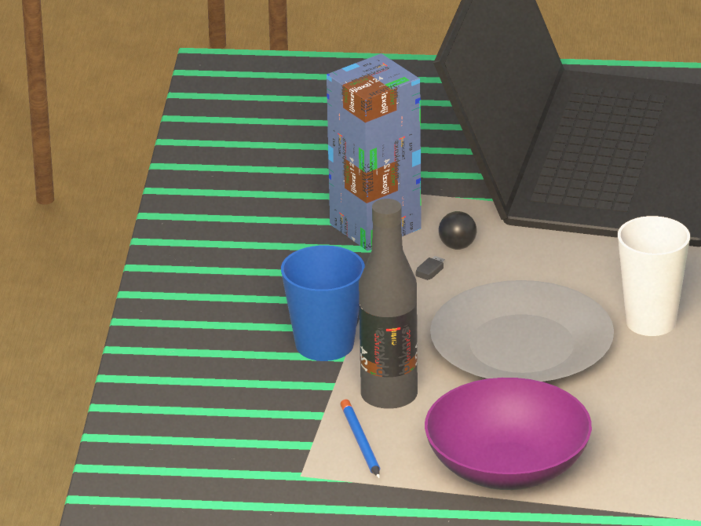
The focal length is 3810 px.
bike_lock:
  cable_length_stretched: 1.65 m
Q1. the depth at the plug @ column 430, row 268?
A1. 4.19 m

